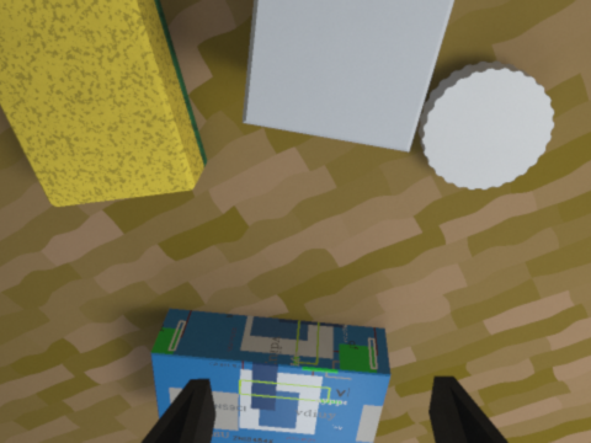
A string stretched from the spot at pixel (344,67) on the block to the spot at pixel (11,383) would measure 320 millimetres.
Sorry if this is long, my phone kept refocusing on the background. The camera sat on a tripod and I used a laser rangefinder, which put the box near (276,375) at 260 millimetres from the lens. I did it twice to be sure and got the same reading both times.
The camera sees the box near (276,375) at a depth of 260 millimetres.
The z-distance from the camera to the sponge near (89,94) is 193 millimetres.
